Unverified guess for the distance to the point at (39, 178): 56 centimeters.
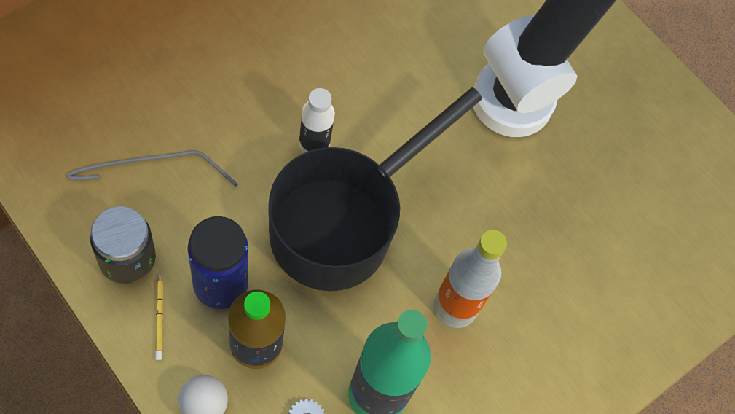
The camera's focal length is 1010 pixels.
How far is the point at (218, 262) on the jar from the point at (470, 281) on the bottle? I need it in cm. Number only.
30
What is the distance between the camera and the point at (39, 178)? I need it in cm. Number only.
136.9
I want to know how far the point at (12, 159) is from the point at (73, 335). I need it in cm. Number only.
60.8
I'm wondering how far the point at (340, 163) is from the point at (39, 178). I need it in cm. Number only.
41.5
